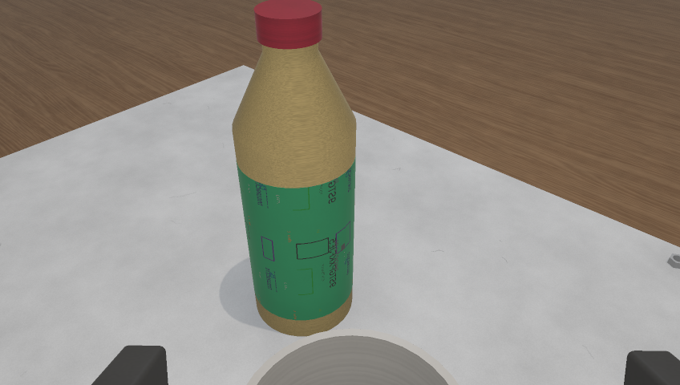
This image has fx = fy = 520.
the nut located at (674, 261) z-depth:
0.36 meters.
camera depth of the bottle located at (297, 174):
0.25 meters.
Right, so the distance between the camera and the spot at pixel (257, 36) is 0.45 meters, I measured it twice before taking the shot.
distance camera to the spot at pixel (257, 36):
0.45 meters.
